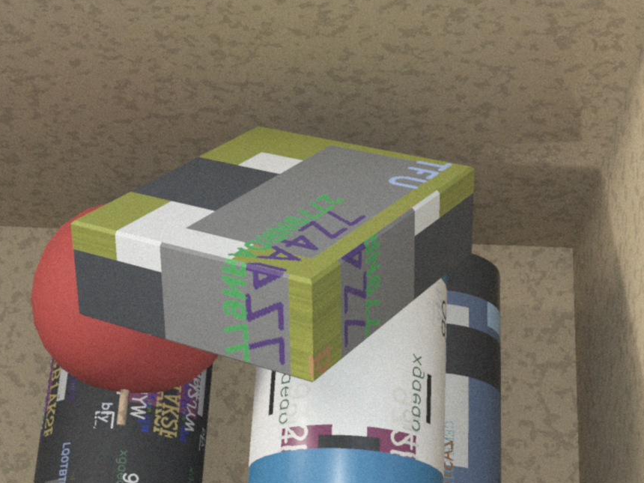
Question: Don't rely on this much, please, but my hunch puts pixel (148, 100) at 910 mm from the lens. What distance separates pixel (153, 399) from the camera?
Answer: 435 mm

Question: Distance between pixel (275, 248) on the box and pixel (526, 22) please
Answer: 103 mm

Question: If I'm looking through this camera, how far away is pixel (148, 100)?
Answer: 428 mm

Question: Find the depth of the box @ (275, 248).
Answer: 330 mm

